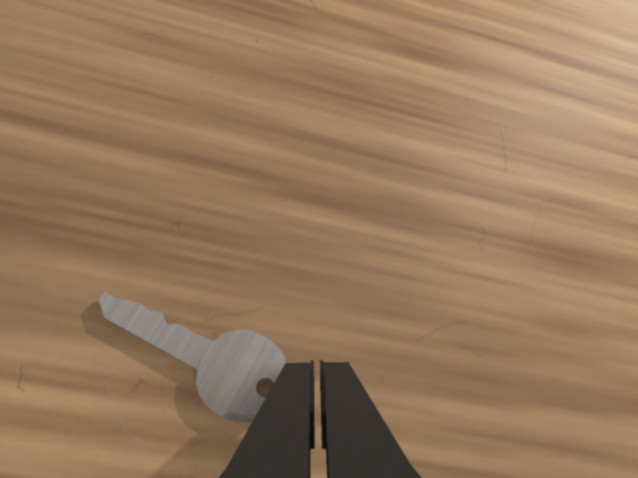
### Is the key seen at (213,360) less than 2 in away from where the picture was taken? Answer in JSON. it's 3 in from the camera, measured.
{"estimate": false}

